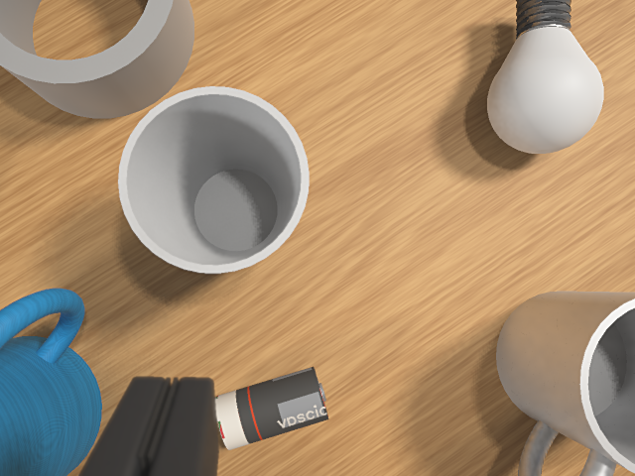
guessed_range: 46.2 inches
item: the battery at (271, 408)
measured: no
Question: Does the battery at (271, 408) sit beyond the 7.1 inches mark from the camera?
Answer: yep

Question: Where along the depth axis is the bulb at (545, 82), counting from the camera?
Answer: Roughly 9.3 inches.

